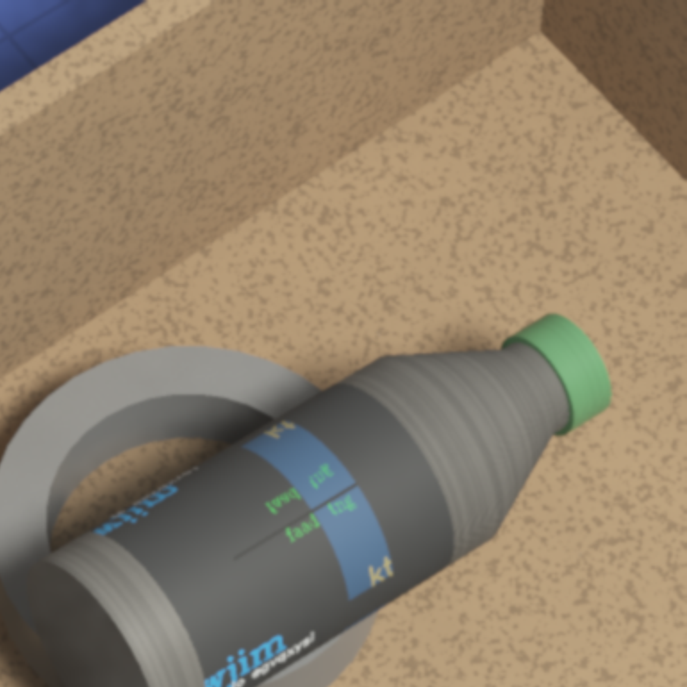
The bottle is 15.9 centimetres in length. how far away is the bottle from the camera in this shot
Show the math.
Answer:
True size = 15.9 cm, as given
Edge pixels: (61, 676), (595, 349)
Size in the image = √((595 - 61)² + (676 - 349)²) = 626 px
Focal length ≈ 4560 px
Distance from the camera = focal length · true size / size in the image = 4560 · 15.9 / 626 = 115.8 cm
